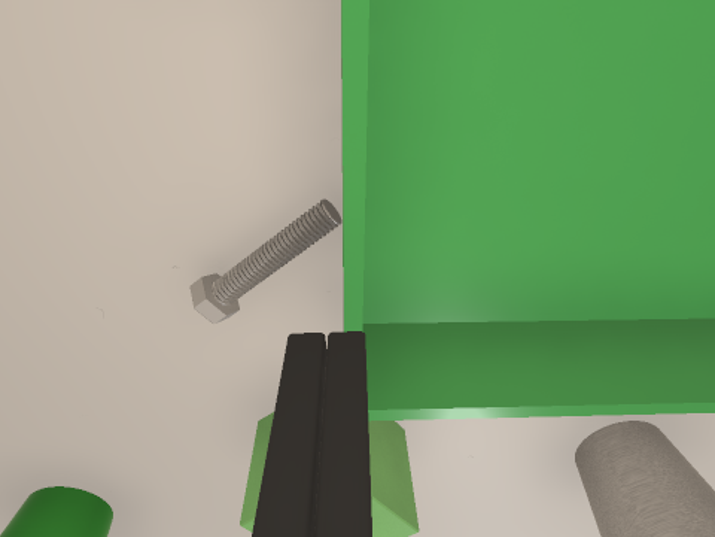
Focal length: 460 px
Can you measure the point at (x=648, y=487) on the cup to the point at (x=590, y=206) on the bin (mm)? 147
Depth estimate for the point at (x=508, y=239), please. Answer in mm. 191
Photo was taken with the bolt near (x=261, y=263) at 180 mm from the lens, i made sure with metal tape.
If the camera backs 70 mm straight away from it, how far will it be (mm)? 250
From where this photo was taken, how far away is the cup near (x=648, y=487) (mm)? 225
